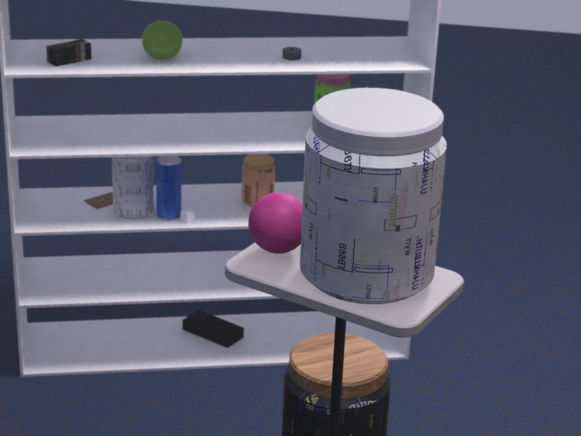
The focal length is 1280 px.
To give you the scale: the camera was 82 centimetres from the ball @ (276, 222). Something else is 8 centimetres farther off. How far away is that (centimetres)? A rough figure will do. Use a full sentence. Going by the figure you gave, it's 90 centimetres.
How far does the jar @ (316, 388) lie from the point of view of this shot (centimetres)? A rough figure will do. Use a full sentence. The jar @ (316, 388) is at a depth of 98 centimetres.
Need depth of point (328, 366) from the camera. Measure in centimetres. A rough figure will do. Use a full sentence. Seen from the camera, point (328, 366) lies at a depth of 100 centimetres.
